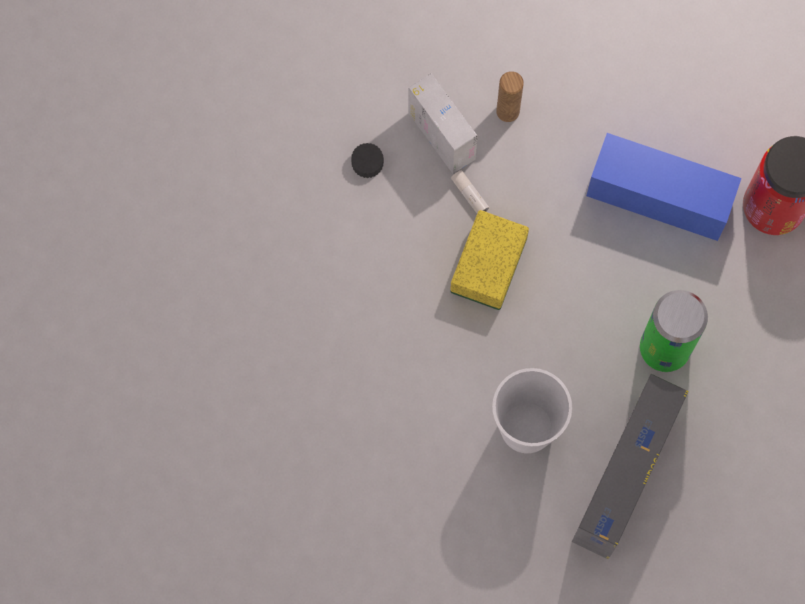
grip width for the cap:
0.03 m.
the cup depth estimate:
2.12 m.
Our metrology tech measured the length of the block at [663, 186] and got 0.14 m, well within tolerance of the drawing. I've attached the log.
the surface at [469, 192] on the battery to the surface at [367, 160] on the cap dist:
0.11 m.
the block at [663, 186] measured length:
0.14 m.
